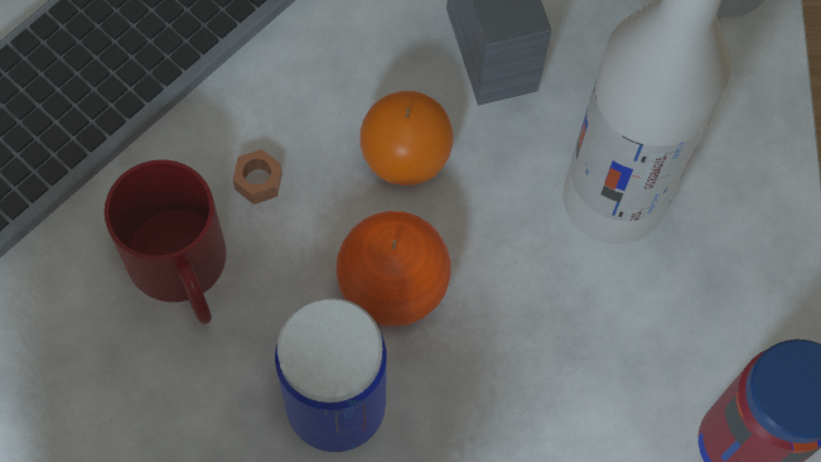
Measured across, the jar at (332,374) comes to 6.7 centimeters.
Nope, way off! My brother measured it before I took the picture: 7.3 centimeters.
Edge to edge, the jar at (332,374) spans 7.3 centimeters.
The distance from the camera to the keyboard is 107 centimeters.
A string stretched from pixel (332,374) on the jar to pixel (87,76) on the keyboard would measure 37.8 centimeters.
